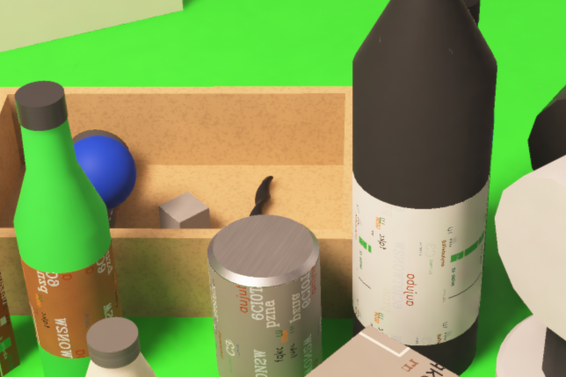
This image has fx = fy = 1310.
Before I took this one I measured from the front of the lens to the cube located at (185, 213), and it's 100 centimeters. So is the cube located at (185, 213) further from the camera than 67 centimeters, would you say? yes
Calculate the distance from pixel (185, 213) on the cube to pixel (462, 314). I get 24.7 centimeters.
